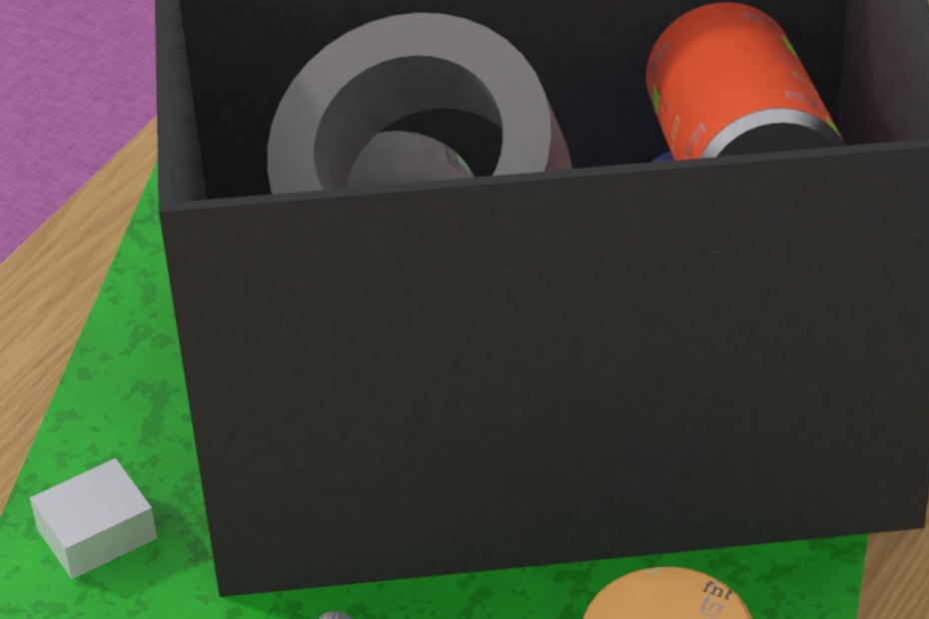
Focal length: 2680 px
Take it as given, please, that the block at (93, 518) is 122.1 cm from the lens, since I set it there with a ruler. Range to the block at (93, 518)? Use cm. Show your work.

Depth ≈ 122.1 cm (from the question)
Answer: 122.1 cm
